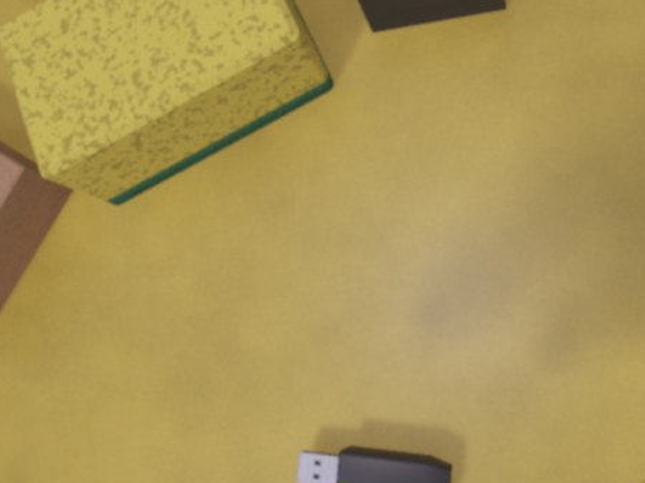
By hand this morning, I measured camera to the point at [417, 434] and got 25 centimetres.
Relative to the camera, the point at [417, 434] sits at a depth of 25 centimetres.
